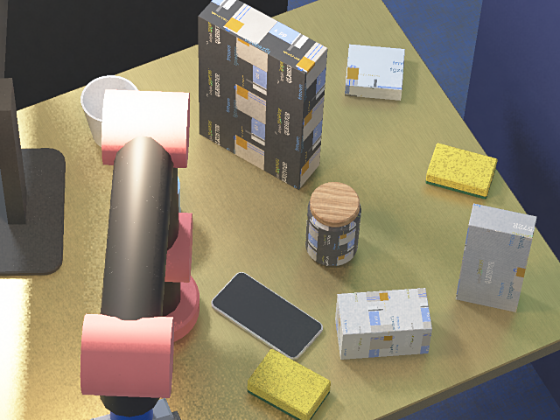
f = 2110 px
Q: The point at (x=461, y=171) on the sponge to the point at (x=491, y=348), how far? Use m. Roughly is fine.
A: roughly 0.3 meters
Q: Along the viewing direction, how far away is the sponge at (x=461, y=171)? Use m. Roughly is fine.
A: roughly 3.1 meters
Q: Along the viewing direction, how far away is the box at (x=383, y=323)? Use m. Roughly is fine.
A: roughly 2.9 meters
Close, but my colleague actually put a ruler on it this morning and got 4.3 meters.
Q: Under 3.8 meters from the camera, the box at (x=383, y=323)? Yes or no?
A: no
